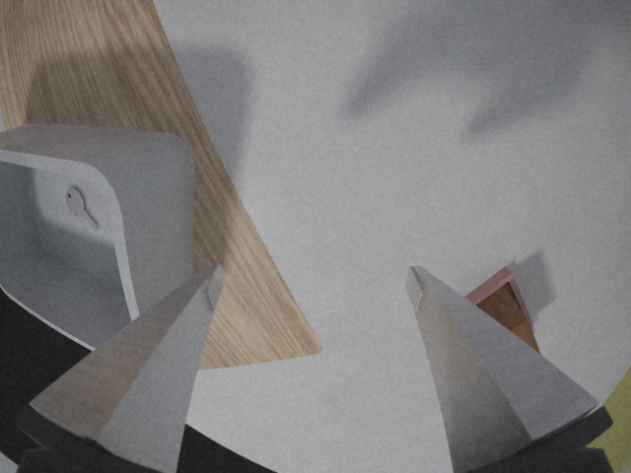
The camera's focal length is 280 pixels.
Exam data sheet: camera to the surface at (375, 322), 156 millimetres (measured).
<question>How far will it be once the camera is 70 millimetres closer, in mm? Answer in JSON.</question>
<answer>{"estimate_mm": 86}</answer>
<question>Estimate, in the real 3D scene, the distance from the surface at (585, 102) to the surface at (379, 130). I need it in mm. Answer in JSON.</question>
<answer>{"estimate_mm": 126}</answer>
